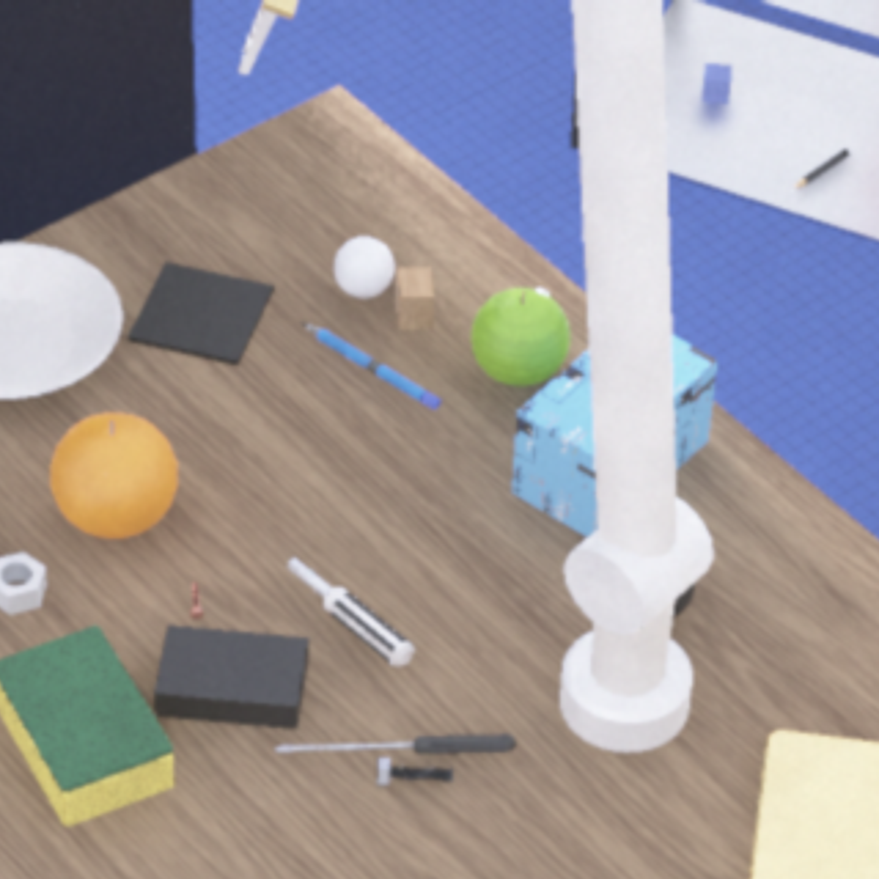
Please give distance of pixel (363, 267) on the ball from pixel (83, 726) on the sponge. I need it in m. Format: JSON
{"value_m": 0.44}
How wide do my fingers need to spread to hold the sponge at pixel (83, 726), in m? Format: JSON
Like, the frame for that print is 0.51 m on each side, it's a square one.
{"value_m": 0.08}
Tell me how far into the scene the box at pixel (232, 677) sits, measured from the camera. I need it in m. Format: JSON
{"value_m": 2.19}
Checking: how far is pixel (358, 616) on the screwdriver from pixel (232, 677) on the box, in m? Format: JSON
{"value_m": 0.09}
